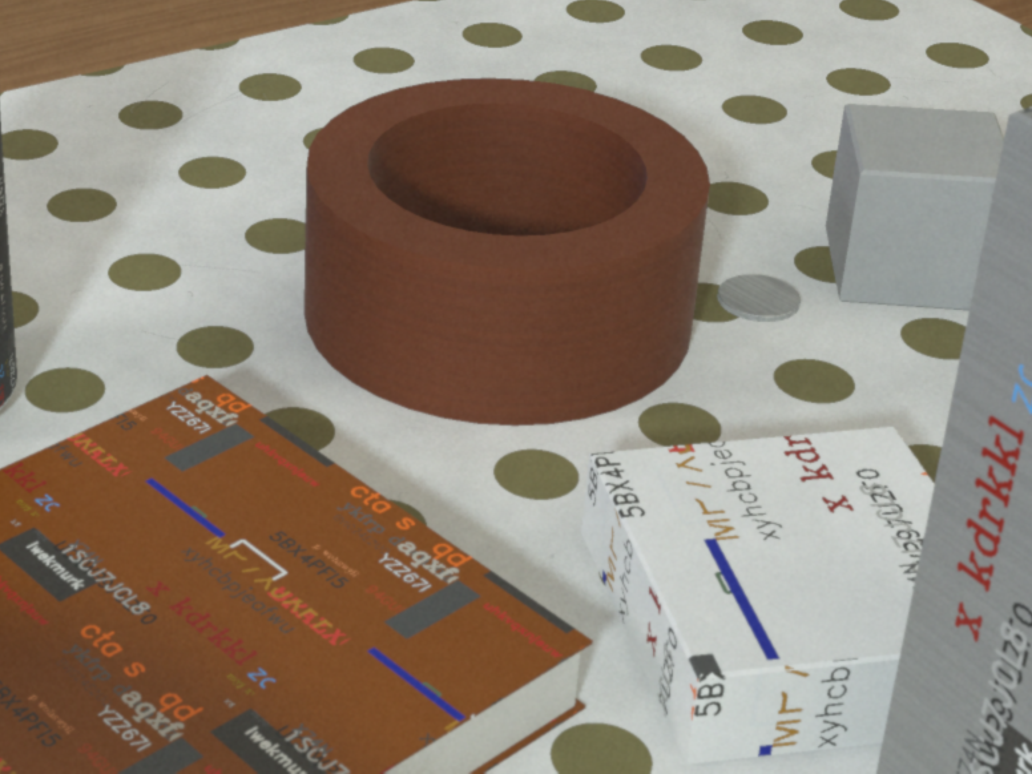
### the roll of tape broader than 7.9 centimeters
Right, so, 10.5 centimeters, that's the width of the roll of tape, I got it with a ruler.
yes

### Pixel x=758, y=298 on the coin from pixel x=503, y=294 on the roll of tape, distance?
10.8 centimeters

